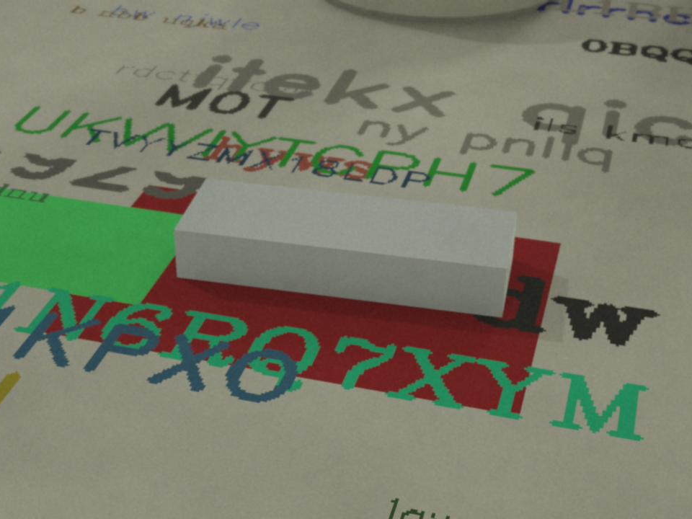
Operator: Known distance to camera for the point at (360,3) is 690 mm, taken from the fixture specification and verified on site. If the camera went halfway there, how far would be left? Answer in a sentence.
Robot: That comes to 345 mm.
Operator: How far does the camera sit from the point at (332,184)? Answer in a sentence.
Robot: The distance from the camera to the point at (332,184) is 531 mm.
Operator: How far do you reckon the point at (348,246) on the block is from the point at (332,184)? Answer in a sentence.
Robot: The Euclidean distance from the point at (348,246) on the block to the point at (332,184) measures 85 mm.
